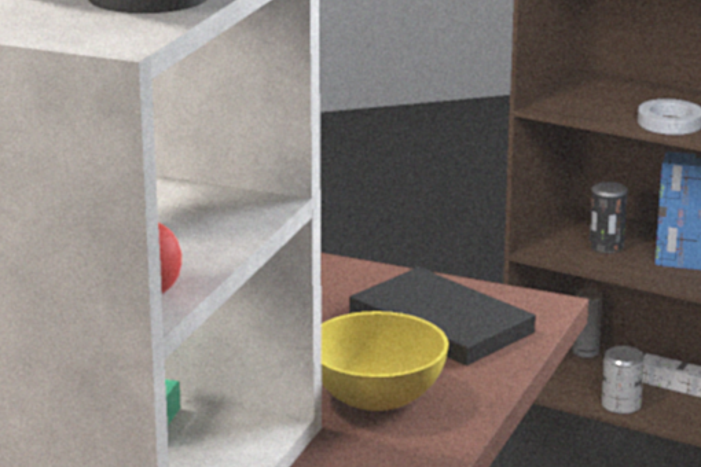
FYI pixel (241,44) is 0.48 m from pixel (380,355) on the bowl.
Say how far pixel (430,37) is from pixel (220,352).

4.53 m

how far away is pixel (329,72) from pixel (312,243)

4.52 m

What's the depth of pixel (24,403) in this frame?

1.76 m

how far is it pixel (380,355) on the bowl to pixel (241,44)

0.48 m

